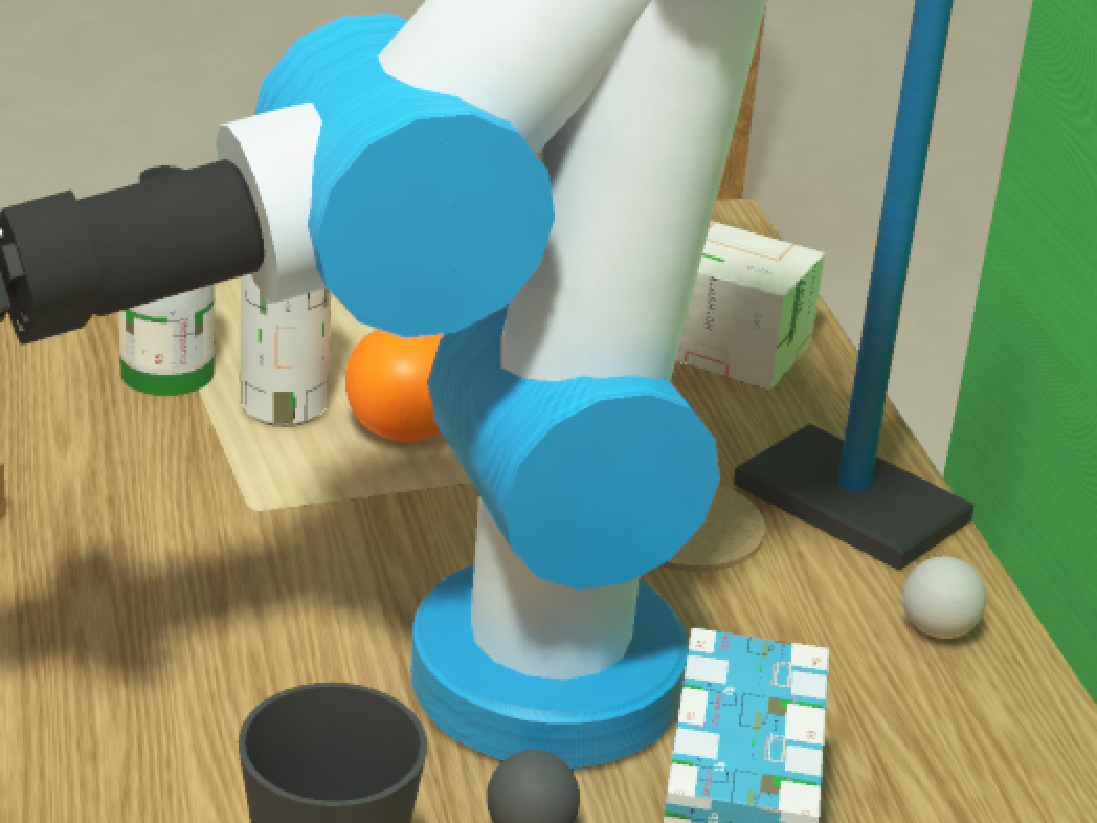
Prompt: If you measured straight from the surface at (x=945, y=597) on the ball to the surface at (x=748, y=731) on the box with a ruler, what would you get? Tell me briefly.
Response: Looks like 21.7 cm.

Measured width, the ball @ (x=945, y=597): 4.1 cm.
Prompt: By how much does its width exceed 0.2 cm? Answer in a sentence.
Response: Going by the figure you gave, it's 3.9 cm.

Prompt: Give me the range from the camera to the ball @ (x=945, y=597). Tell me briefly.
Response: 115.2 cm from the camera.

